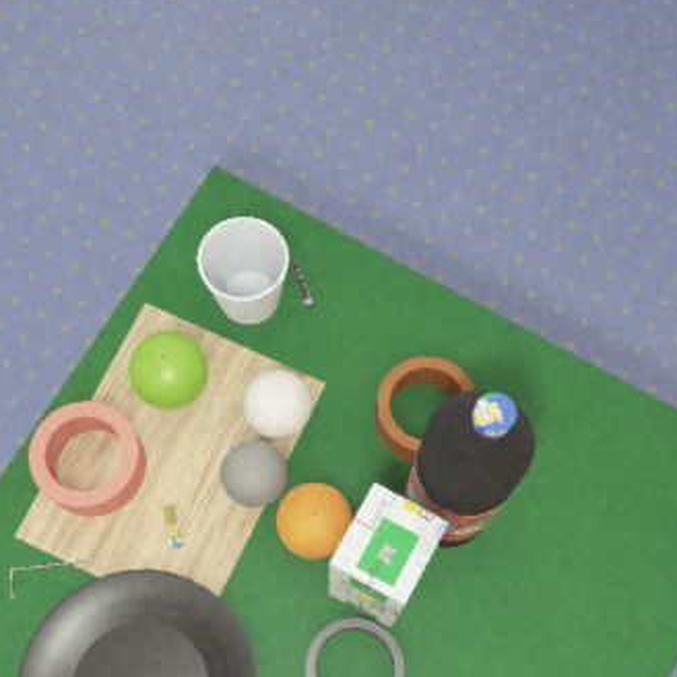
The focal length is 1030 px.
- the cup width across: 91 millimeters
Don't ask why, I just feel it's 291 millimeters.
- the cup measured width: 91 millimeters
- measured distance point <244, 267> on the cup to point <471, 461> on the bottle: 425 millimeters
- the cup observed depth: 1096 millimeters
